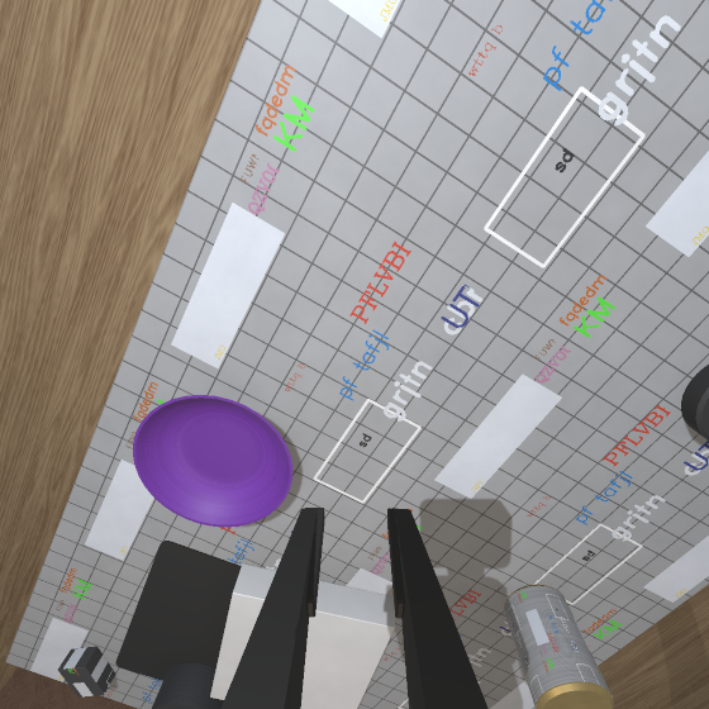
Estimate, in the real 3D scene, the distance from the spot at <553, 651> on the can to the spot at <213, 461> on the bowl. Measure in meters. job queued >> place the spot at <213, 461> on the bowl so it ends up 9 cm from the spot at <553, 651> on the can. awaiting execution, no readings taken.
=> 0.403 metres
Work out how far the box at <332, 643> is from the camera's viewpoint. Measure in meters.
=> 0.469 metres
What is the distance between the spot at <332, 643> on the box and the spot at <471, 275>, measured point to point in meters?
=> 0.448 metres
